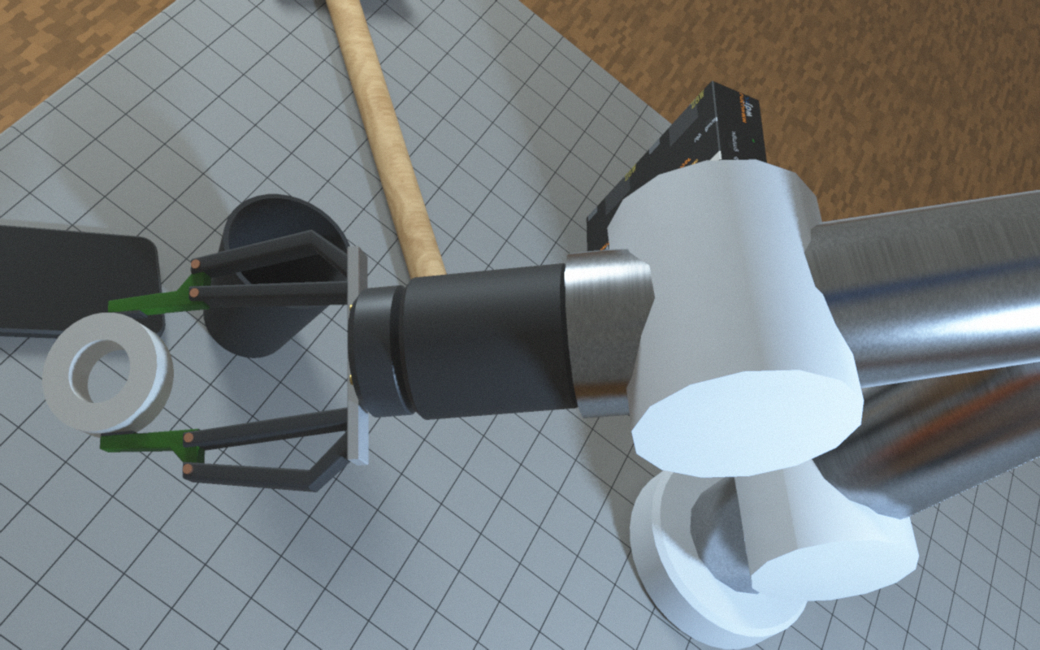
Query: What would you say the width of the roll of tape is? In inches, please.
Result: I'd say 2.5 inches.
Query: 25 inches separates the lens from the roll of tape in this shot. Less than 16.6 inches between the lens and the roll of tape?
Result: Nope.
